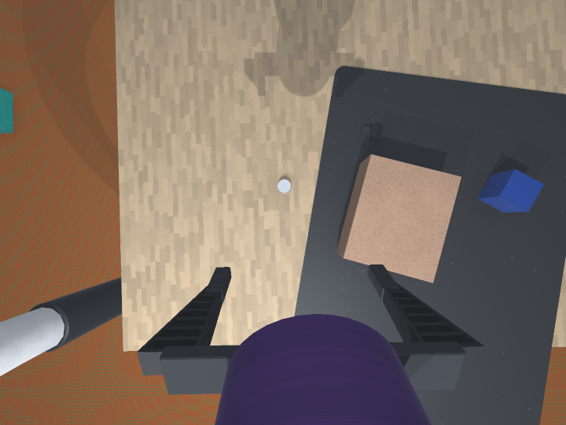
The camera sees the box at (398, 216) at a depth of 380 millimetres.
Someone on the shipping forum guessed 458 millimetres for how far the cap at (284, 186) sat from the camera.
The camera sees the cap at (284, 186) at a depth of 453 millimetres.
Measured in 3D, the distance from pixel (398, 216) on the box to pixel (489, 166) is 215 millimetres.
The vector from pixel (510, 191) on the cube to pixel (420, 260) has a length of 181 millimetres.
